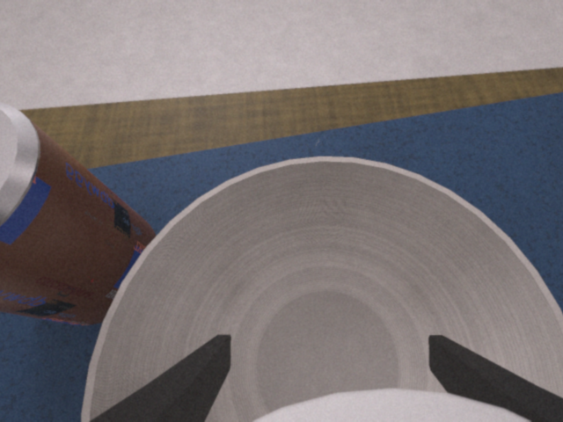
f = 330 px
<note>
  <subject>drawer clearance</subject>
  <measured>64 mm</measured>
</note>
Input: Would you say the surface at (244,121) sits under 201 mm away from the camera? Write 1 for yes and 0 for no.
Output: 0
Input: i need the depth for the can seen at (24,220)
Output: approx. 120 mm
